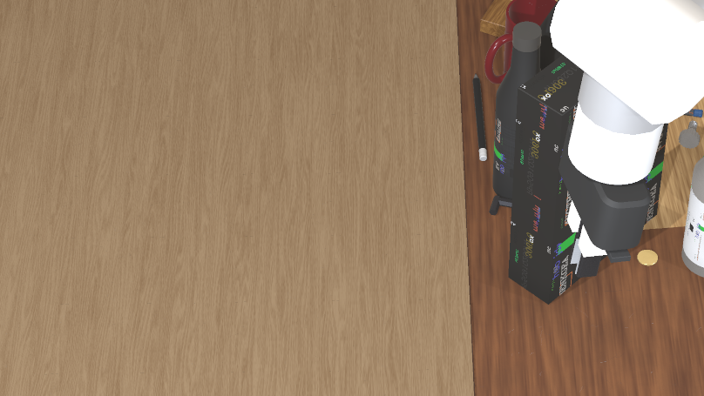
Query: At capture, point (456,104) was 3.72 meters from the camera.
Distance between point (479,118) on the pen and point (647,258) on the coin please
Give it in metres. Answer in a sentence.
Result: Point (479,118) on the pen and point (647,258) on the coin are 0.28 meters apart.
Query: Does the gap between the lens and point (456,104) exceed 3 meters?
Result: yes
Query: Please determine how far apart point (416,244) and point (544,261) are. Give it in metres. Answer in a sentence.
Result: The vector from point (416,244) to point (544,261) has a length of 1.34 meters.
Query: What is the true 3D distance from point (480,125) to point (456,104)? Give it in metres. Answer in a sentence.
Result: The 3D distance between point (480,125) and point (456,104) comes to 1.36 meters.
